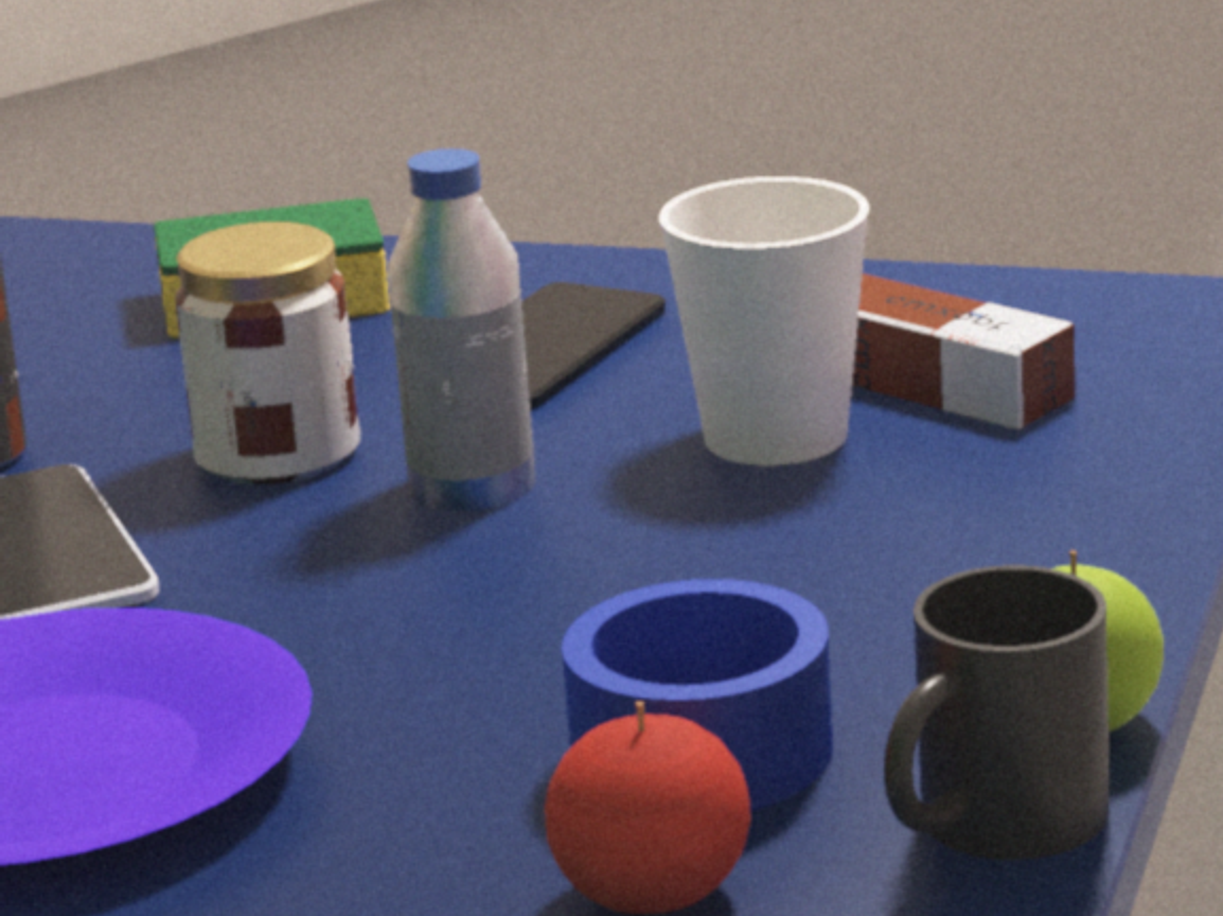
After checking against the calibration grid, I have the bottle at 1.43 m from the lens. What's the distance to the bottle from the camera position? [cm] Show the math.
Distance = 143.0 cm (your figure)
No estimate is needed, so the answer is 143.0 cm.
